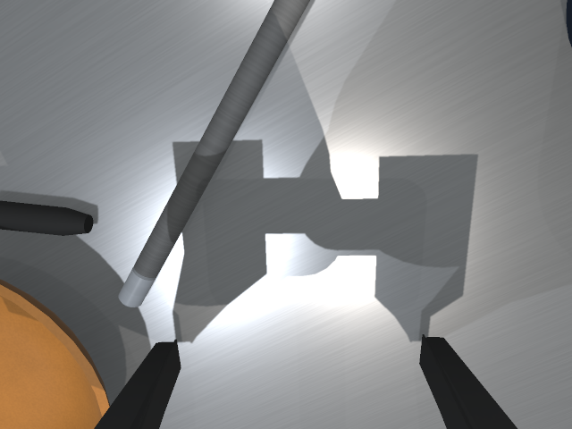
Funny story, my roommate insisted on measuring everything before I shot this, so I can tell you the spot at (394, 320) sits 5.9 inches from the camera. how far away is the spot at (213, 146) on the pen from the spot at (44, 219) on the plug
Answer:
2.5 inches
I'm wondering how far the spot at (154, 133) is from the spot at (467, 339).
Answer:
I get 5.4 inches.
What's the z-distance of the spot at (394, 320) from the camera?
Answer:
According to the information above, 5.9 inches.
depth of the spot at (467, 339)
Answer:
It's 6 inches away.
